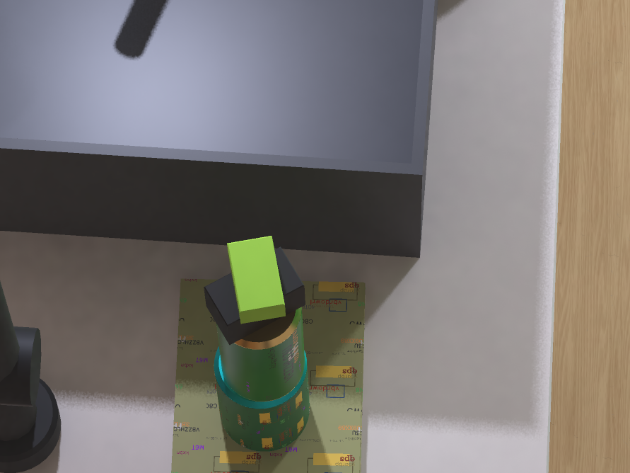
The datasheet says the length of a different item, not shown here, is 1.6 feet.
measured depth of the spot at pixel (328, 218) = 8.9 feet.
